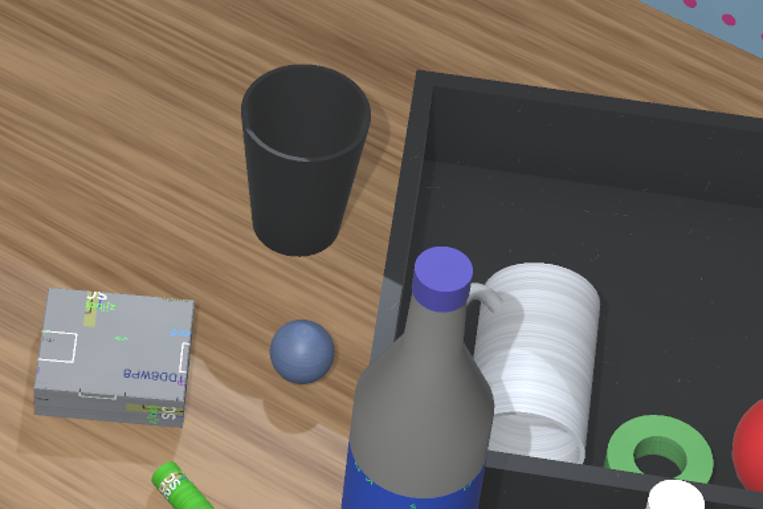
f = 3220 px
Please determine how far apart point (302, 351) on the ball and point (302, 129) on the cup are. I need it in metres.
0.16

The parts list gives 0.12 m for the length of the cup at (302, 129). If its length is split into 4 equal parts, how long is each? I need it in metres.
0.03

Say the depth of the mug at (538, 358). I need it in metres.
1.86

